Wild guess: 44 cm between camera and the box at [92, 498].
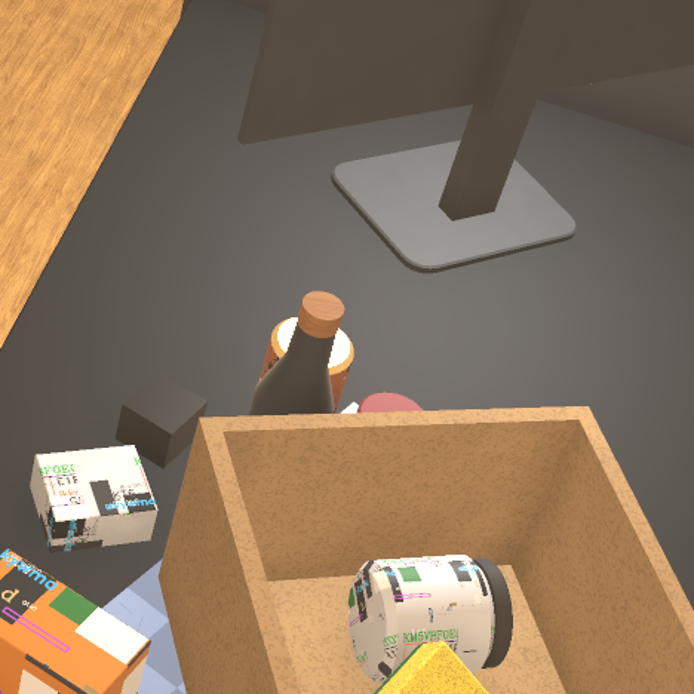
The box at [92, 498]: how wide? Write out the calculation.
Depth: about 123.6 cm
Endpoints: (35, 504), (150, 490)
Span in pixels = sqrt((150 - 35)^2 + (504 - 490)^2) = 116 px
Focal length: about 1650 px
Real span = depth * span in pixels / focal length = 123.6 * 116 / 1650 = 8.7 cm
